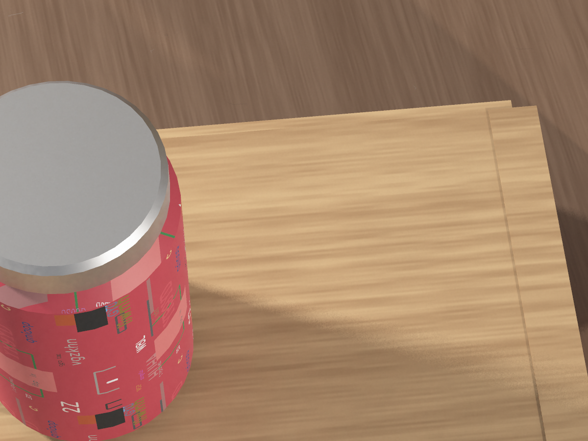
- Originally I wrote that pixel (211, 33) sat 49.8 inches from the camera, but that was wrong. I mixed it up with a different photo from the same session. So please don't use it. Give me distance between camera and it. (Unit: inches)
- Looks like 40.3 inches.
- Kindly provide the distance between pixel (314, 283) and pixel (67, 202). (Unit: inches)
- I'd say 5.7 inches.
